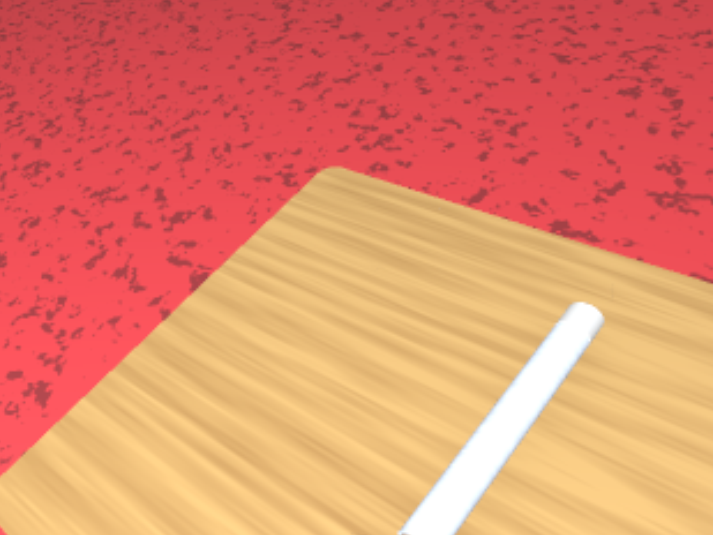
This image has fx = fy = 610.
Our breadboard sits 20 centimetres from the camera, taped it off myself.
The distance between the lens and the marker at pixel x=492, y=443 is 22.5 centimetres.
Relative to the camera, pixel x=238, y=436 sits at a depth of 24.9 centimetres.
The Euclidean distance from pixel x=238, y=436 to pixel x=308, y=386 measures 3.8 centimetres.
